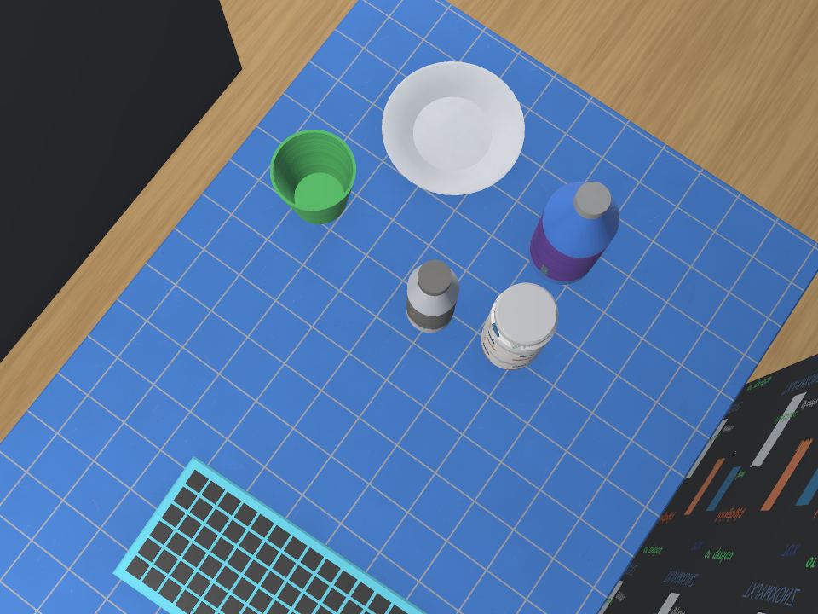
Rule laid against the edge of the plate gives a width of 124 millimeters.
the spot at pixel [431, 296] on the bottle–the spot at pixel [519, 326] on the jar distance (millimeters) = 70
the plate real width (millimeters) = 124
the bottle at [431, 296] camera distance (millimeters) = 735
